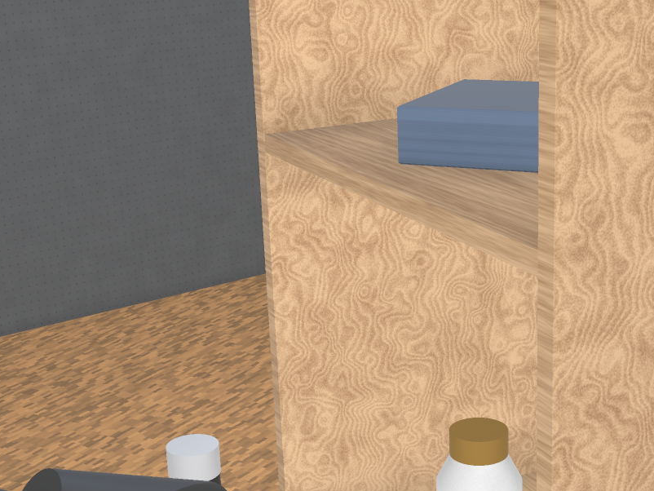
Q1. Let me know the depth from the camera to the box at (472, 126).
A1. 54.8 centimetres

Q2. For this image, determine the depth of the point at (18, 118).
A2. 363.5 centimetres

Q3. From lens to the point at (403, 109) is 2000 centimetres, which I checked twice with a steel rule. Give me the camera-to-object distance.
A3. About 56.1 centimetres, going by the photo. Is 2000 centimetres a typo?

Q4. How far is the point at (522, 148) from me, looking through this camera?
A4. 54 centimetres

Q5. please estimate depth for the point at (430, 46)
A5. 68.2 centimetres

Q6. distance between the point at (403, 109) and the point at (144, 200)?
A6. 341.2 centimetres

